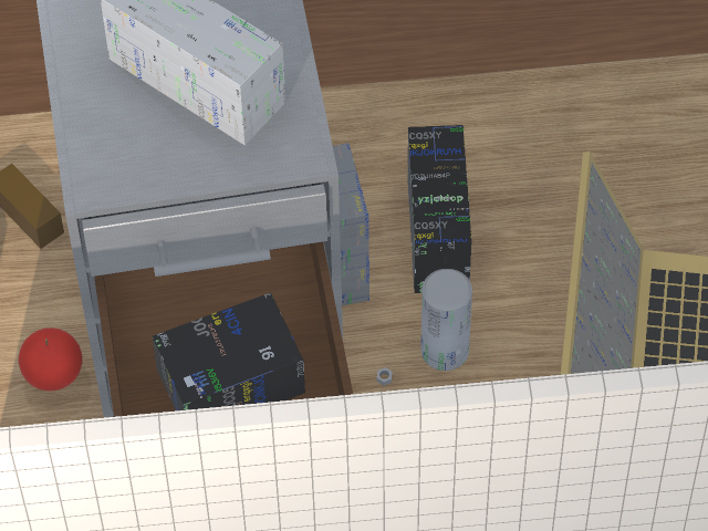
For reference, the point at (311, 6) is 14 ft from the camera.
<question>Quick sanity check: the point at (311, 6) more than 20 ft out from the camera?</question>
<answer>No.</answer>
